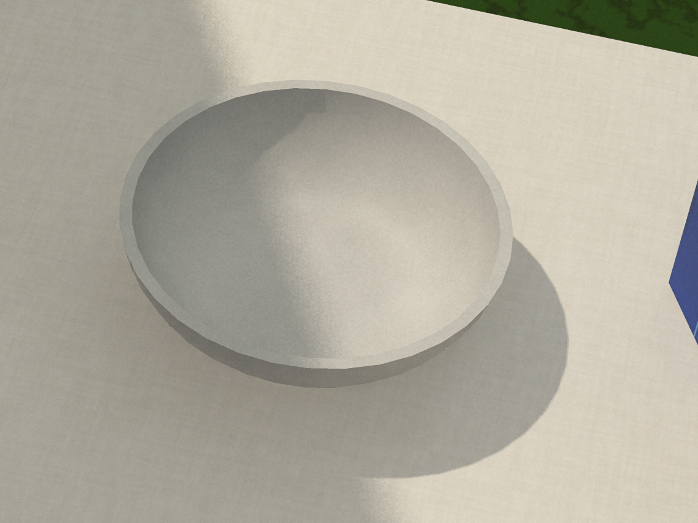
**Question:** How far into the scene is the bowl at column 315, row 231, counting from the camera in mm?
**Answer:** 592 mm.

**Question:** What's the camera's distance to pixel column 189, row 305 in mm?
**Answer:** 568 mm.

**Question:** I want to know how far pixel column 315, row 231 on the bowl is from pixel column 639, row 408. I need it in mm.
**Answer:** 91 mm.

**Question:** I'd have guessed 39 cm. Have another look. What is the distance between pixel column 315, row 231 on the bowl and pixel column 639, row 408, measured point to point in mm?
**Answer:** 91 mm.

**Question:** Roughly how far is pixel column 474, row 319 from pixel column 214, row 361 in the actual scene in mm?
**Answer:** 64 mm.

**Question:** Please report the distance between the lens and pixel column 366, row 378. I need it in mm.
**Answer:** 540 mm.

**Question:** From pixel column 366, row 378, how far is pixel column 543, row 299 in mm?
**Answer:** 68 mm.

